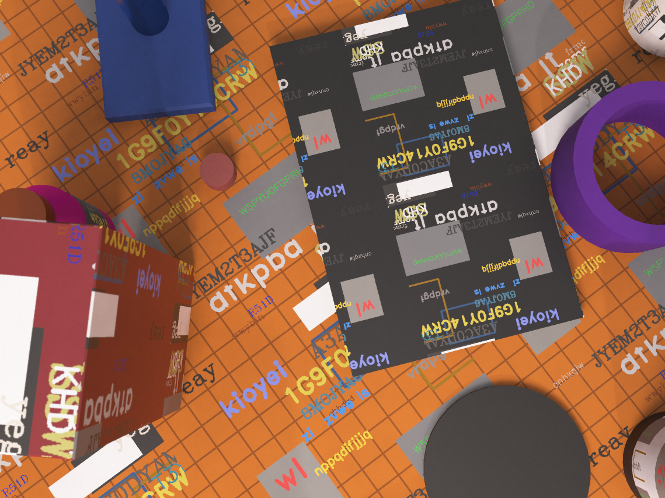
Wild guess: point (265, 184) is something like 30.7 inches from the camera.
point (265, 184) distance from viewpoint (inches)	19.2
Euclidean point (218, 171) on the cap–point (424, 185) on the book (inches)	5.2
